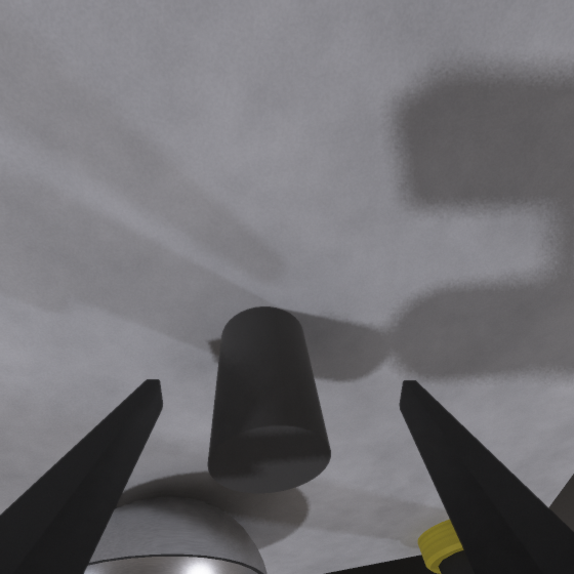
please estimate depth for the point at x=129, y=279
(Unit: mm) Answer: 125
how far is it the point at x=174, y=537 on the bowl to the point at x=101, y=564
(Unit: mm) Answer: 120
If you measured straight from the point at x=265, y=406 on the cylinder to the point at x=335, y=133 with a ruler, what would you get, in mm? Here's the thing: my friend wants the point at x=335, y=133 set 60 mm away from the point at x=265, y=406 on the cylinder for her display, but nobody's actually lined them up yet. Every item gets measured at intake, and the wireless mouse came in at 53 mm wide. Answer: 92
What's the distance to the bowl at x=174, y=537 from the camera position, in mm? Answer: 170
